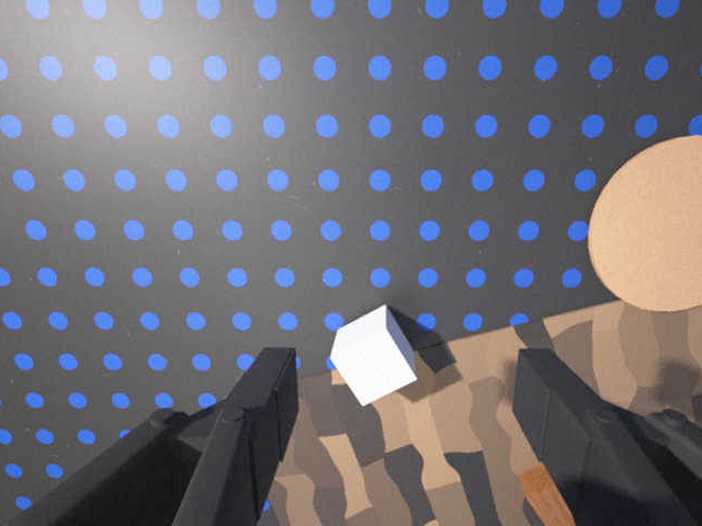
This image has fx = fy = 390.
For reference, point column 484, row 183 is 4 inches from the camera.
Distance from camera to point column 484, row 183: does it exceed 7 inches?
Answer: no
